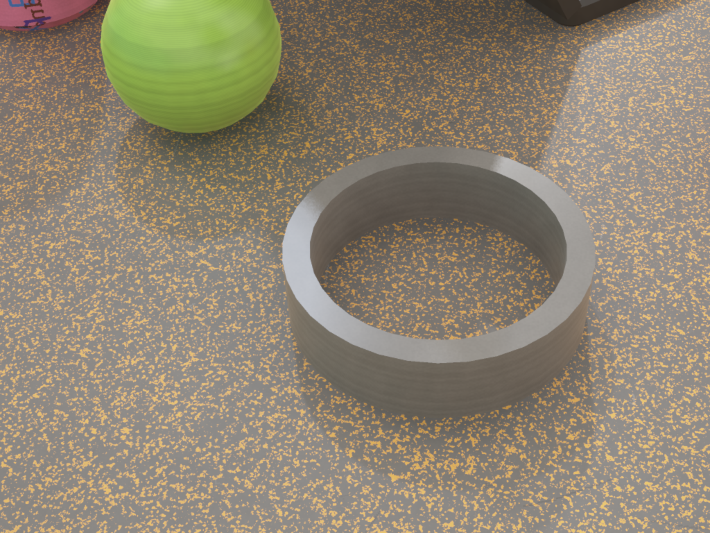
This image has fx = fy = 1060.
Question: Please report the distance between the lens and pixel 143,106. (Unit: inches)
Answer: 14.6

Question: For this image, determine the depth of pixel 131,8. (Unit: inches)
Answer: 14.2

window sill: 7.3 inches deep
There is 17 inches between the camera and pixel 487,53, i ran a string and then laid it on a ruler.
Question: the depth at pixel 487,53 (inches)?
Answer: 17

